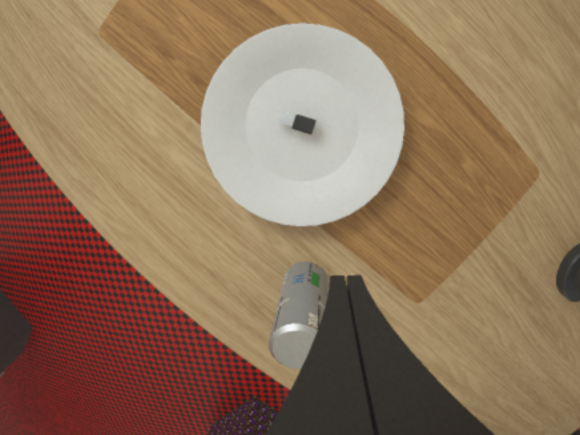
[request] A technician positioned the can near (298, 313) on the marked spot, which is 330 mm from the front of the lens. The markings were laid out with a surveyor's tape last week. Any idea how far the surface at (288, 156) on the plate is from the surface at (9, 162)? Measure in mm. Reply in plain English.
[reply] I get 1755 mm.
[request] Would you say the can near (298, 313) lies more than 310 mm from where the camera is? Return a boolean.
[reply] True
